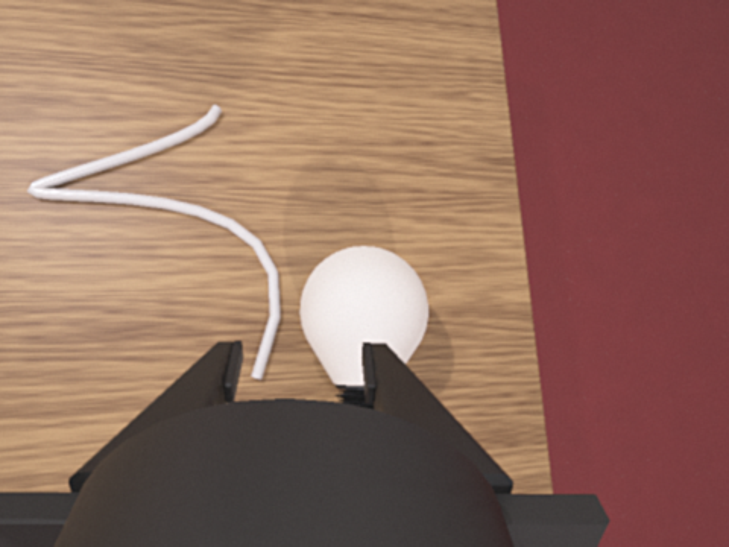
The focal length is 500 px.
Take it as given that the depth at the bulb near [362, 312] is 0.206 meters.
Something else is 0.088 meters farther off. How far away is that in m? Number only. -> 0.294
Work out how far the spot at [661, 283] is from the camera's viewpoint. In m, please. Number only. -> 1.449
